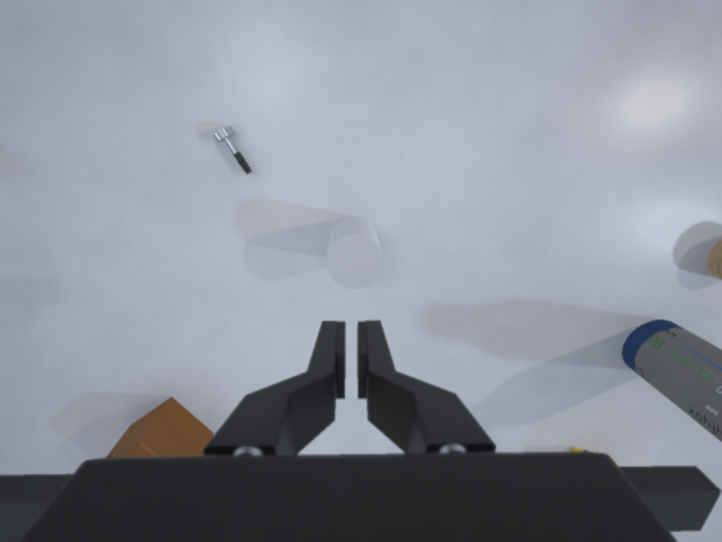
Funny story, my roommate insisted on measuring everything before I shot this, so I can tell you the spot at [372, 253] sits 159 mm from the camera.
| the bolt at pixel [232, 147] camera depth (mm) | 172 |
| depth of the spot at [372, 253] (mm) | 159 |
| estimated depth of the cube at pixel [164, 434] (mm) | 208 |
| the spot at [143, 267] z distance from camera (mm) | 199 |
